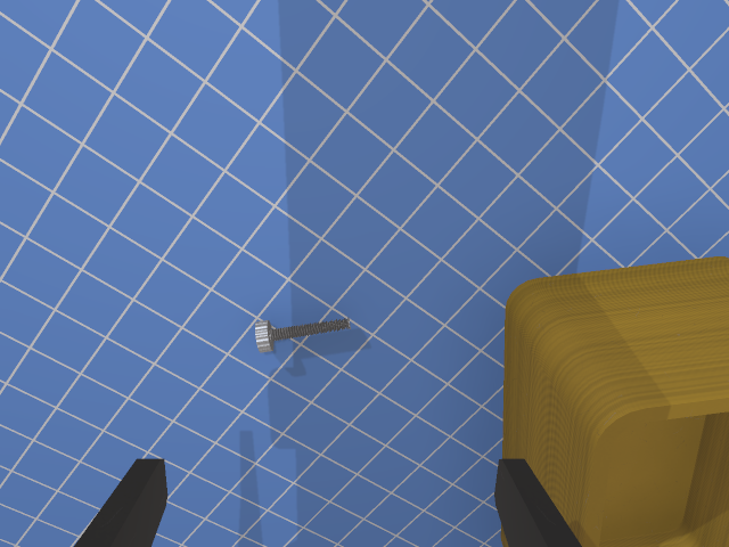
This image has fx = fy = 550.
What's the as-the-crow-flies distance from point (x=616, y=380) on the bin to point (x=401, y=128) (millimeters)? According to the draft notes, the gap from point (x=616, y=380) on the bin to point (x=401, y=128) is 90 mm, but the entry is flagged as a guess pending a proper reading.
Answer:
104 mm
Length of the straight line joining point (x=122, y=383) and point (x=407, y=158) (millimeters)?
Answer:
144 mm
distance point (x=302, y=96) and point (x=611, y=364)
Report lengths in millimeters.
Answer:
127 mm
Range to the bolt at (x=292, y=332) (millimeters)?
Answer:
210 mm
